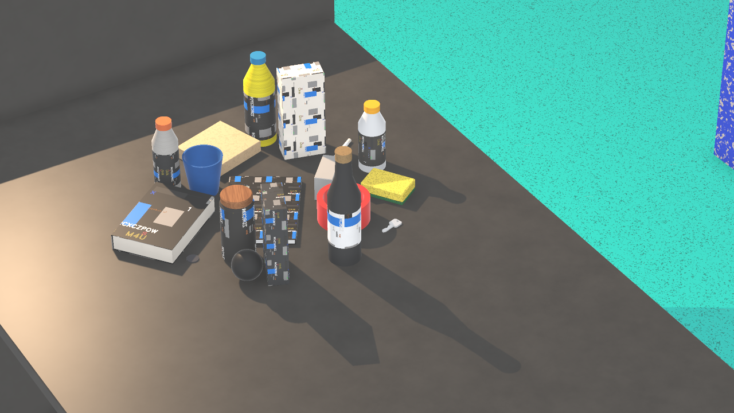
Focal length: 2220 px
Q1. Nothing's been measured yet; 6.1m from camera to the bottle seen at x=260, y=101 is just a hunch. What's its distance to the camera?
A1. 4.23m from the camera.

